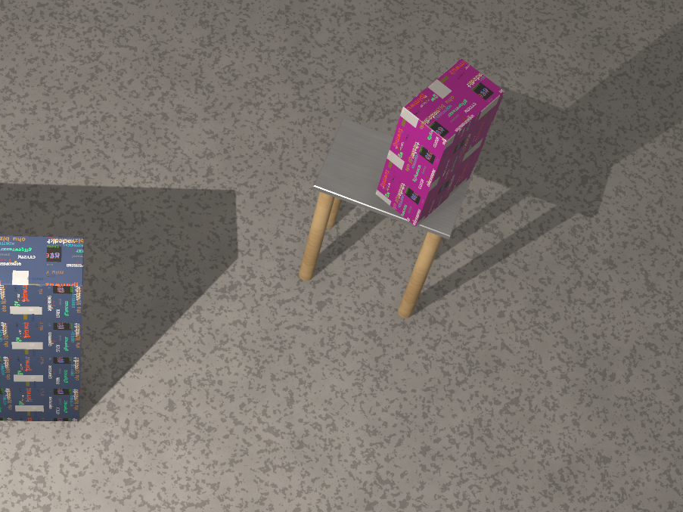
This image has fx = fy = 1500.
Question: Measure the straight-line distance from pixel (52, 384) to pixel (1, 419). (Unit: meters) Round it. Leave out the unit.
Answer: 0.1

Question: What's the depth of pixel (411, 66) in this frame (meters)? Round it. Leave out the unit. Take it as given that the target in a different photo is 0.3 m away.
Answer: 2.1

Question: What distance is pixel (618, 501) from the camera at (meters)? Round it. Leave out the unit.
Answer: 1.8

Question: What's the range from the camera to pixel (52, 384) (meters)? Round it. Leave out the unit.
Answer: 1.7

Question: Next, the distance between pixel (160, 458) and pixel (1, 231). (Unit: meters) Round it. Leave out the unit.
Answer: 0.4

